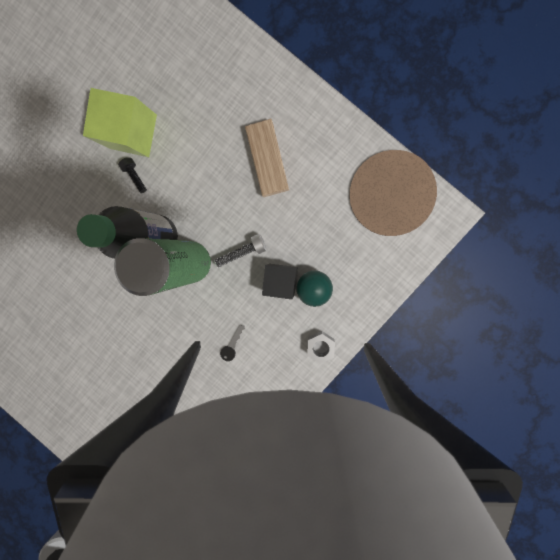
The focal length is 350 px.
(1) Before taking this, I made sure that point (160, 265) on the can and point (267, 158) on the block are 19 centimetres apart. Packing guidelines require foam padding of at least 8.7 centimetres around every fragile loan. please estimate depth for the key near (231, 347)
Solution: approximately 46.3 centimetres
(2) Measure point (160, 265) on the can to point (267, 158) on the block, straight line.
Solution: 19 centimetres
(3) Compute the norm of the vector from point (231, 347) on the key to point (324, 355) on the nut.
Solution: approximately 12.1 centimetres
